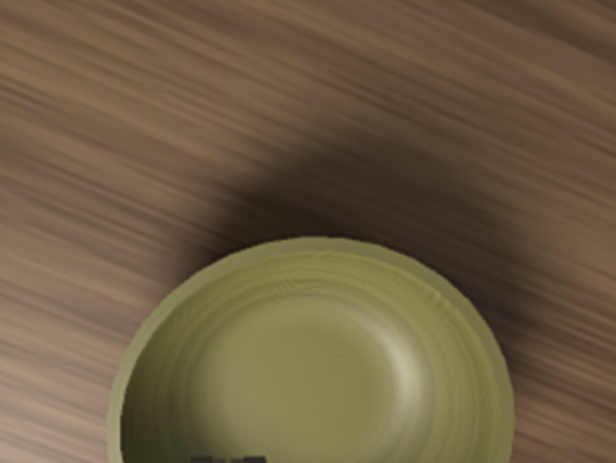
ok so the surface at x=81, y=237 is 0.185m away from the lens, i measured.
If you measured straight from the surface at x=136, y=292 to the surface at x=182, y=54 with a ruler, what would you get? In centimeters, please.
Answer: 6.7
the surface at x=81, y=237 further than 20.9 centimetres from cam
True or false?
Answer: false
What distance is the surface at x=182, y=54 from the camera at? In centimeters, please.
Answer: 18
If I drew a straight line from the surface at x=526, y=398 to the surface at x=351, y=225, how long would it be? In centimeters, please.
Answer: 7.5
